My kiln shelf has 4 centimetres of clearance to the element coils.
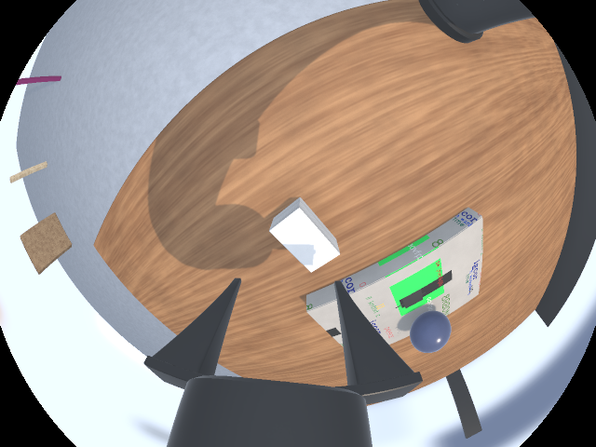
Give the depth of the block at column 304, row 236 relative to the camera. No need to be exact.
Approx. 17 centimetres.
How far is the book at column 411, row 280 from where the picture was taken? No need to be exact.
Approx. 20 centimetres.
